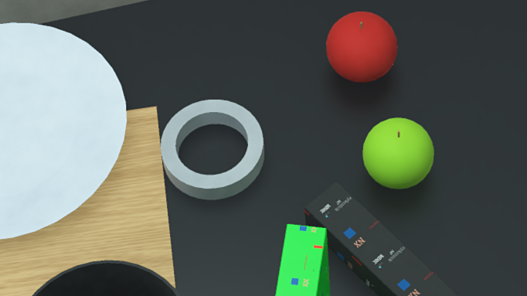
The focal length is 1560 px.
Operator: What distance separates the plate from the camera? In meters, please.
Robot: 1.67
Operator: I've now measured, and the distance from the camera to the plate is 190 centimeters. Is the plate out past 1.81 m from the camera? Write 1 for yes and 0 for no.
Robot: 1
